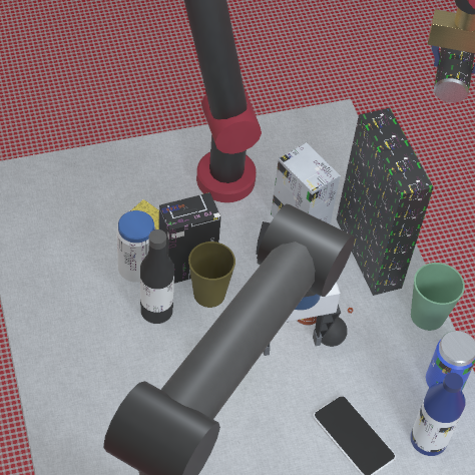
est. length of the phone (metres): 0.15
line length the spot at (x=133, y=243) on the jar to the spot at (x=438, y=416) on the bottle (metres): 0.61
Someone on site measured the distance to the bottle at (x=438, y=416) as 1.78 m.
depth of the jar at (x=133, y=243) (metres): 1.97
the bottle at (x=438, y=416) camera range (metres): 1.78
